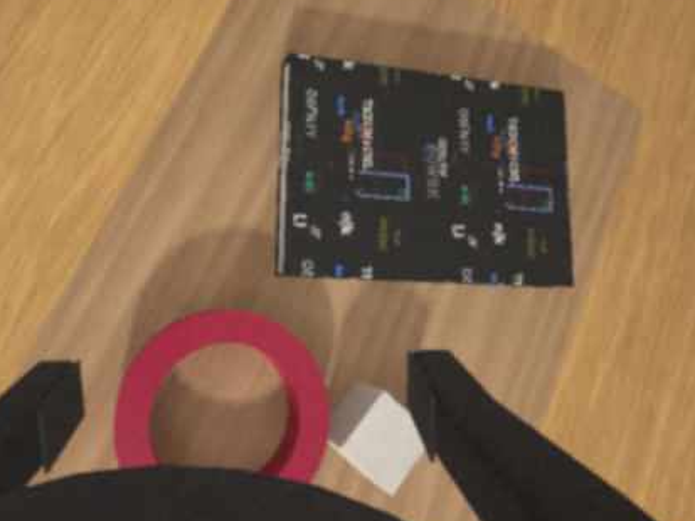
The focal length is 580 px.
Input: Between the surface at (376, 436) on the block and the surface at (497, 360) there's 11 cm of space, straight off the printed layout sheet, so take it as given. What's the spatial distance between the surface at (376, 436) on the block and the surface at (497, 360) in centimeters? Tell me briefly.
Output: No need to estimate: it's 11 cm.
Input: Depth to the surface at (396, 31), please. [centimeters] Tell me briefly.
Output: Depth: 37 cm.
